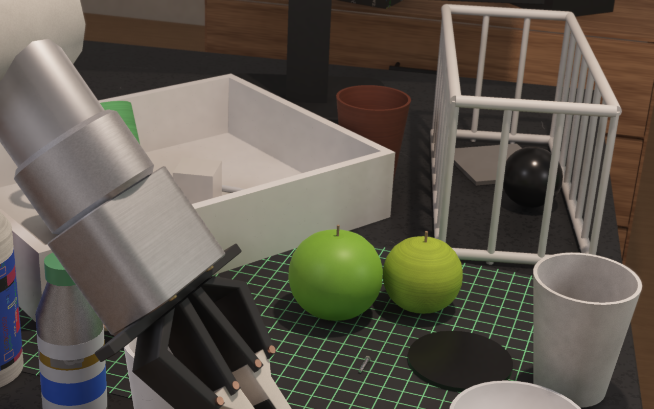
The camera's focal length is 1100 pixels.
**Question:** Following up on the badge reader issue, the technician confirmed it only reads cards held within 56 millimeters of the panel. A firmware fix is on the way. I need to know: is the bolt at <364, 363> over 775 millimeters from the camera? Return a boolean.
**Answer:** True

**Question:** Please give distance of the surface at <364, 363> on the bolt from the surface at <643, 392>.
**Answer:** Approximately 1645 millimeters

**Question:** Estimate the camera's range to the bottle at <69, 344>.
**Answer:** Approximately 778 millimeters

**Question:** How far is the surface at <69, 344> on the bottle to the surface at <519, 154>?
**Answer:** Approximately 591 millimeters

